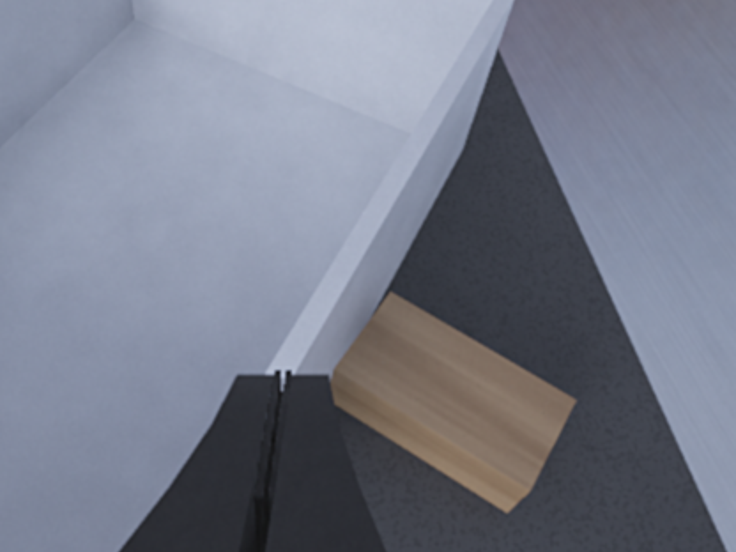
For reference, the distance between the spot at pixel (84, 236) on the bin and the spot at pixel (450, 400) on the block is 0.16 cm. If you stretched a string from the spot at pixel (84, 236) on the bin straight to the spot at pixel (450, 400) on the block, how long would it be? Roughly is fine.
0.16 cm can't be right. It looks like about 0.16 metres.
